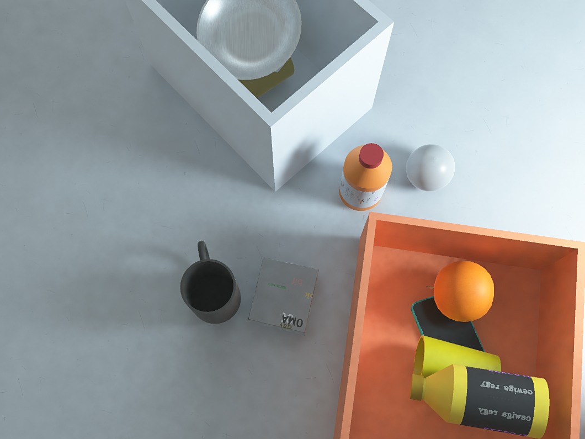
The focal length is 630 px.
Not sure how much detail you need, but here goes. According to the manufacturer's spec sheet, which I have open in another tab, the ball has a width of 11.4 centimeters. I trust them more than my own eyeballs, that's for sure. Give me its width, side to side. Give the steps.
True size = 11.4 cm, as given
There's nothing to calculate: the width is 11.4 cm.
